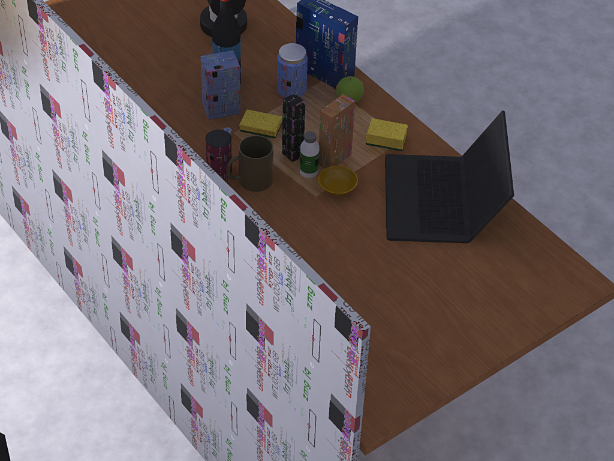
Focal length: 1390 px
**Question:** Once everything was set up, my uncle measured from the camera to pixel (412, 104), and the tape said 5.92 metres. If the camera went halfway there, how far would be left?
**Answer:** 2.96 metres

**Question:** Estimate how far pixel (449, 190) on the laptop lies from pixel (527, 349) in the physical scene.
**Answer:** Approximately 0.63 metres

